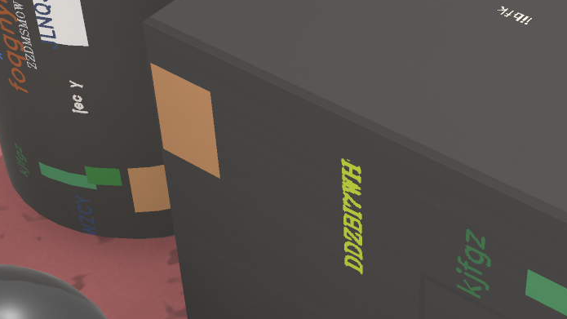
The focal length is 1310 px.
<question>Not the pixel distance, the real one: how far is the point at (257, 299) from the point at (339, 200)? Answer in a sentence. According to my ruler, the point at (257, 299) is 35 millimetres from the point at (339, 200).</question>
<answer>Measured point to point, the point at (257, 299) and the point at (339, 200) are 35 millimetres apart.</answer>
